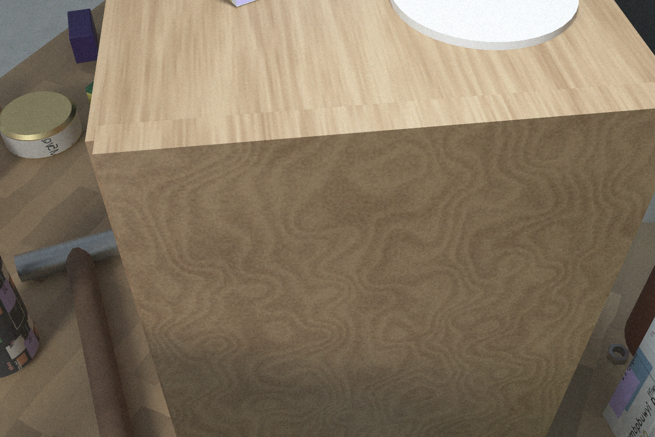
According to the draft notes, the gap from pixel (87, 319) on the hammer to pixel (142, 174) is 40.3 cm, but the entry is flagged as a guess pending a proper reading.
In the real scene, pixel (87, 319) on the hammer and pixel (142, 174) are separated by 40.9 cm, point to point.
